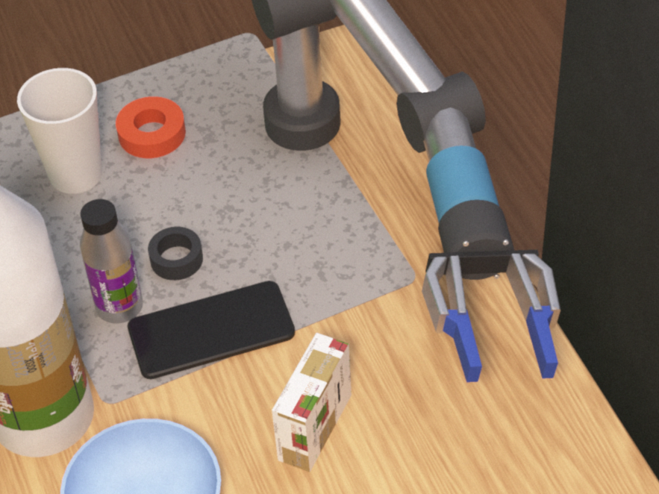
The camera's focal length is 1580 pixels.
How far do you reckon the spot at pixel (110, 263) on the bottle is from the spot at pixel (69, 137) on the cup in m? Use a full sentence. The Euclidean distance from the spot at pixel (110, 263) on the bottle to the spot at pixel (69, 137) on the cup measures 0.16 m.
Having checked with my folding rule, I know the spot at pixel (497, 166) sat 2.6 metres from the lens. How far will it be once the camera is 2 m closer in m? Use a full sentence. That would be 0.6 m.
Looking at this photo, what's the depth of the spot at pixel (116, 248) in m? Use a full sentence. Measured from the camera, the spot at pixel (116, 248) is 1.36 m away.
